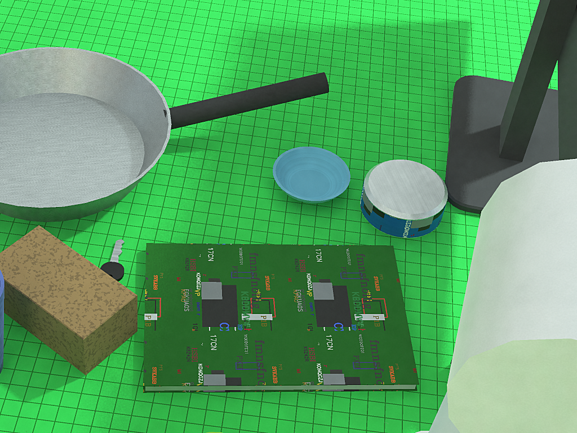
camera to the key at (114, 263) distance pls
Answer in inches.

40.2 in

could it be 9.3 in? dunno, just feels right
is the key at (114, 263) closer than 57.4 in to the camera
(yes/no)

yes

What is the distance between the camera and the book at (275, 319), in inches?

38.7 in

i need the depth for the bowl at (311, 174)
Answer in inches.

44.4 in

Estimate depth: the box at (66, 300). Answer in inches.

36.3 in

